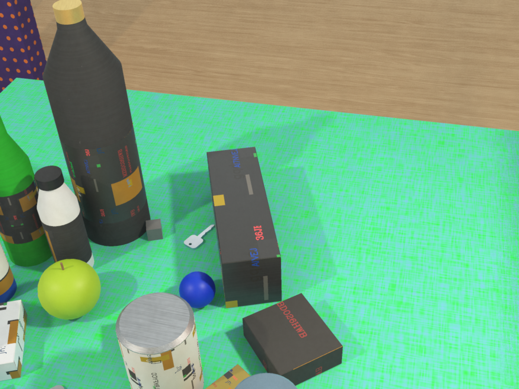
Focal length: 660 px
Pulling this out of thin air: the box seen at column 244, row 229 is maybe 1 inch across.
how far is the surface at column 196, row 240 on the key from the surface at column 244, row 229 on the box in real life 4.5 inches
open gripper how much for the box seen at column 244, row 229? 2.6 inches
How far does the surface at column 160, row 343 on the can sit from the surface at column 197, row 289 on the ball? 5.9 inches
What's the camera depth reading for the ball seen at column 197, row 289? 29.3 inches
